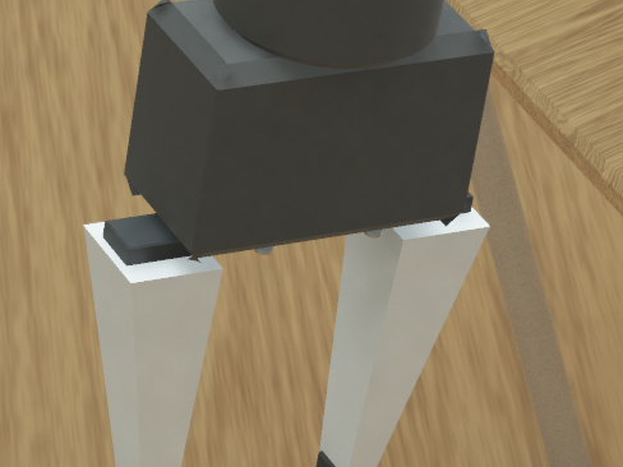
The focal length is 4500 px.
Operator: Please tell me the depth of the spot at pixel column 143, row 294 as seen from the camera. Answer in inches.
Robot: 47.5 inches
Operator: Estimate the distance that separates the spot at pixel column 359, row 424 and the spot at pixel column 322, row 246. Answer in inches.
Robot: 82.2 inches
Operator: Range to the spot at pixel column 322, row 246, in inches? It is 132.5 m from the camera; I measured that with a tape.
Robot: That 132.5 m doesn't fit this picture. I'd estimate 132.5 inches.
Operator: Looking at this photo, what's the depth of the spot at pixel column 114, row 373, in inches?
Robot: 48.9 inches
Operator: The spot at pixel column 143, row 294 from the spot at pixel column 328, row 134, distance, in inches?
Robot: 2.6 inches
